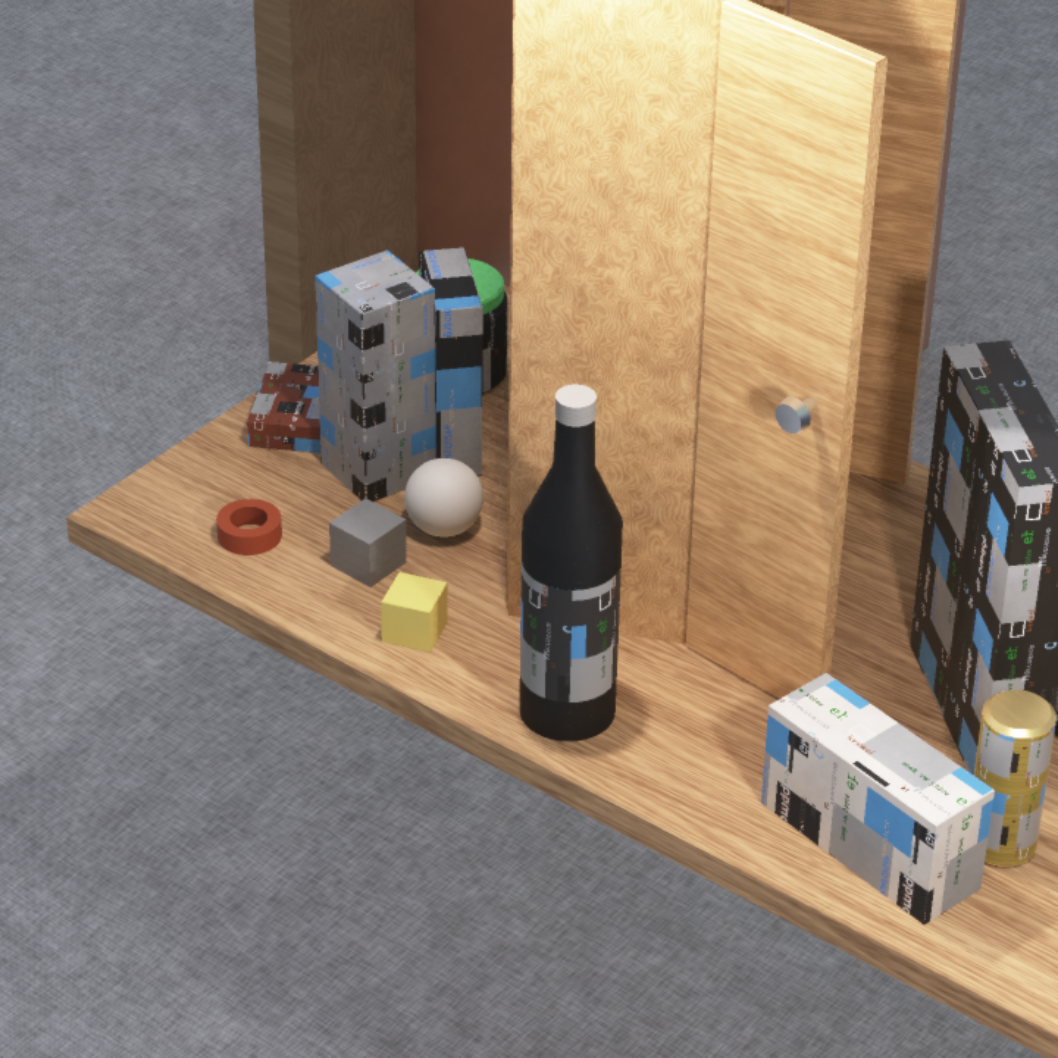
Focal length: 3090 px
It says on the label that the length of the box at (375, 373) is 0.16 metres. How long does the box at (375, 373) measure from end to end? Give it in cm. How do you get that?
Physical size = 16.0 cm (as stated)
No estimate is needed, so the answer is 16.0 cm.
